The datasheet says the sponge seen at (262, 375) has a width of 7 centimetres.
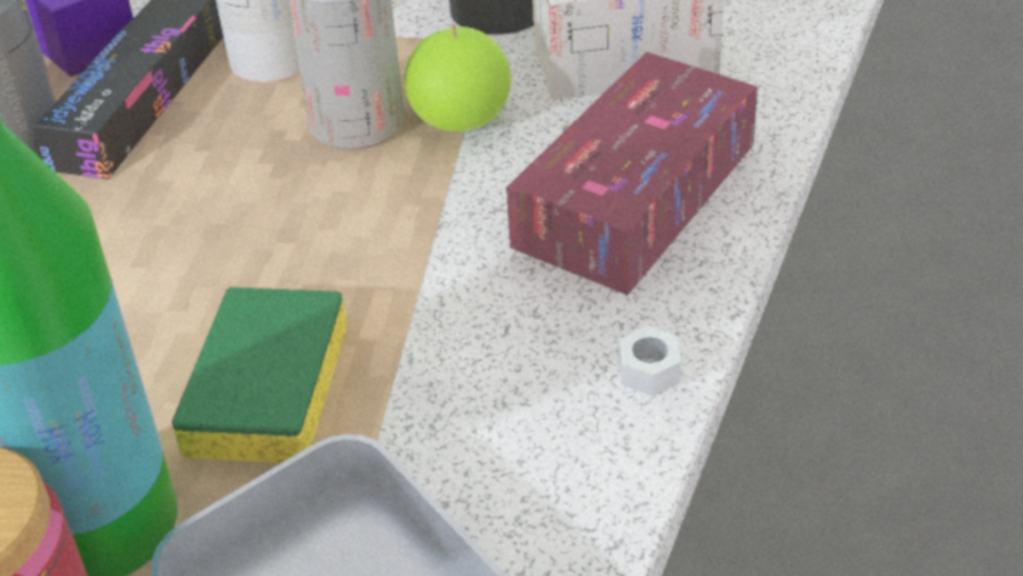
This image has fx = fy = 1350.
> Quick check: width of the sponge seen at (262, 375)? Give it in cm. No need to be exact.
7 centimetres
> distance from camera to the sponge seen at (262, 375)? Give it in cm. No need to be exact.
approximately 69 centimetres
